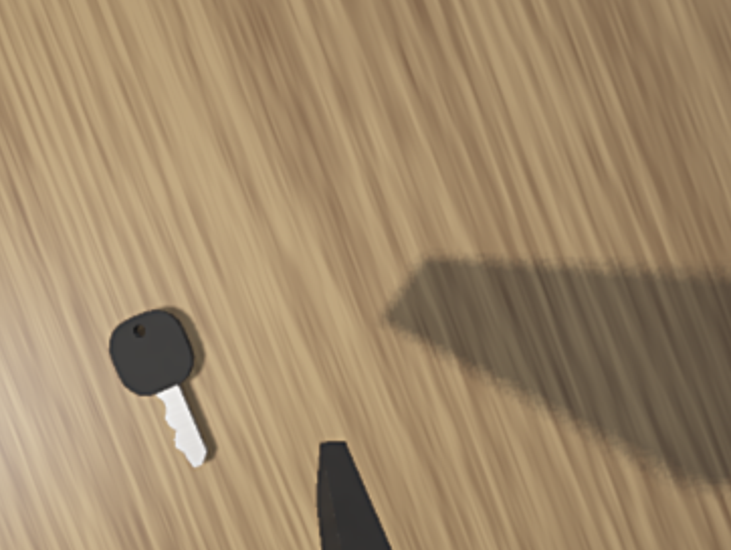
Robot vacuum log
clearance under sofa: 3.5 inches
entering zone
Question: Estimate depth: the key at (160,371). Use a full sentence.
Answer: The distance between the lens and the key at (160,371) is 7.2 inches.

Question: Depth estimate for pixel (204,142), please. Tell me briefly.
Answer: In camera coordinates, pixel (204,142) has a depth of 7.4 inches.

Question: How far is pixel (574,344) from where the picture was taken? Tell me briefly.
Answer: The camera is separated from pixel (574,344) by 7.2 inches.

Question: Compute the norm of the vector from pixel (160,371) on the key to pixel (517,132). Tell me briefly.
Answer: Straight-line distance, pixel (160,371) on the key to pixel (517,132): 4.6 inches.

